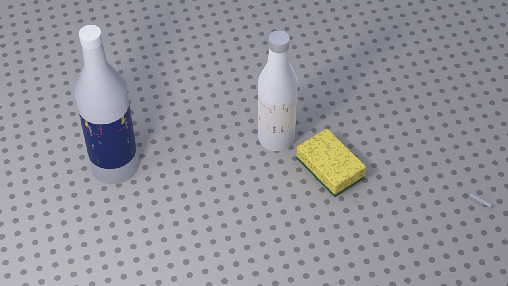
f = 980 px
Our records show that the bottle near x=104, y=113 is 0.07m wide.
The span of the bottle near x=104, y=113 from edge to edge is 0.07m.
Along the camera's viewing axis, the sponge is 1.46m out.
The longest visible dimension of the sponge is 0.1m.
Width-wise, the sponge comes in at 0.07m.
